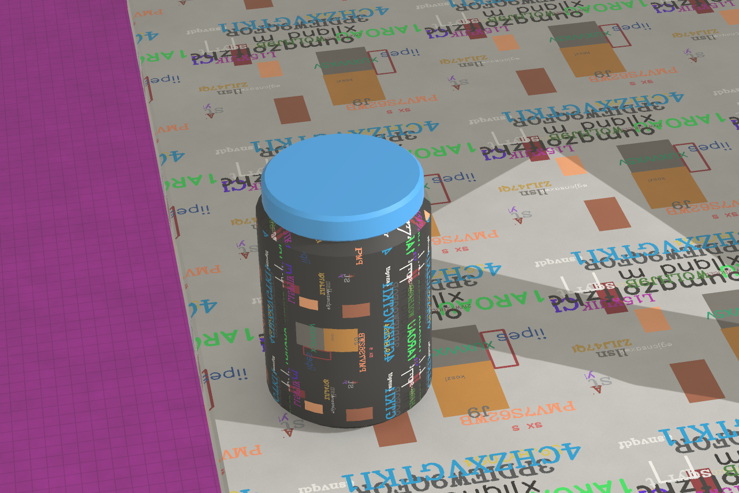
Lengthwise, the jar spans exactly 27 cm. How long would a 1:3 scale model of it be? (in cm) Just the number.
9

